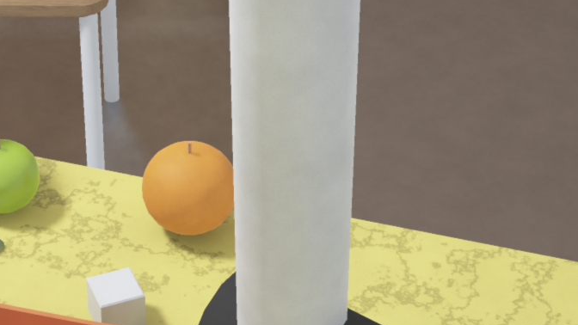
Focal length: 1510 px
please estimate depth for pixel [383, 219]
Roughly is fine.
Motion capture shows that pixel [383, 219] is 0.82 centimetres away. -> 0.82 centimetres can't be right. It looks like about 258 centimetres.
